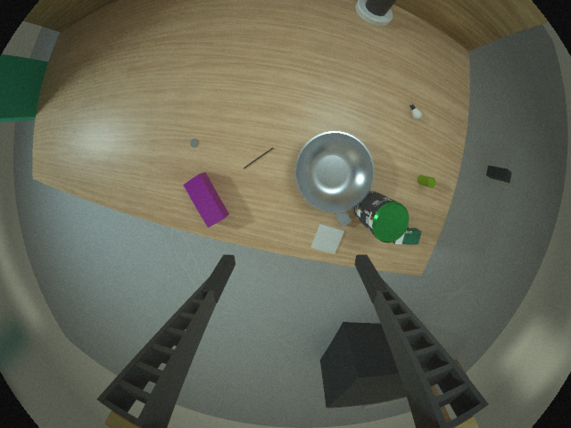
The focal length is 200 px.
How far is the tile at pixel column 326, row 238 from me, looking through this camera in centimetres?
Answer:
It's about 43.2 centimetres away.
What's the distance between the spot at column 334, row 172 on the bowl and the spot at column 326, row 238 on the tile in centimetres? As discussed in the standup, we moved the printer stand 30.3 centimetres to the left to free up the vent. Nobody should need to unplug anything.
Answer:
I get 14.2 centimetres.
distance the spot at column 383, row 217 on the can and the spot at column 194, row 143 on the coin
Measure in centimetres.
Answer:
That's roughly 39 centimetres.
